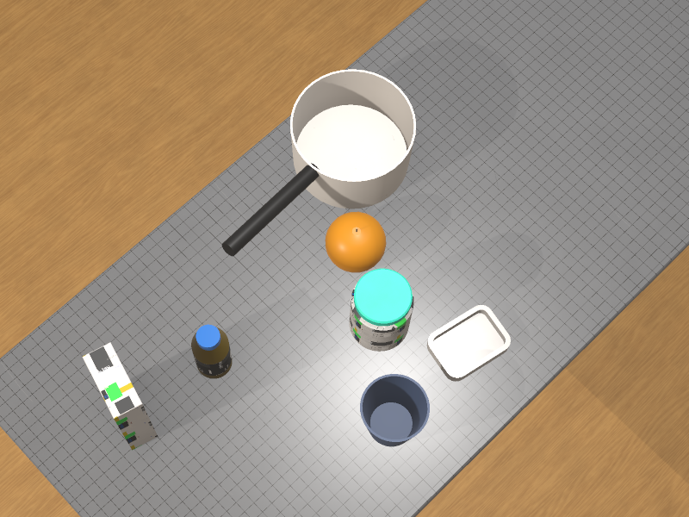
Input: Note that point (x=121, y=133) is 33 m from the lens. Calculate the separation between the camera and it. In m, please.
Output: That 33 m doesn't fit this picture. I'd estimate 2.62 m.
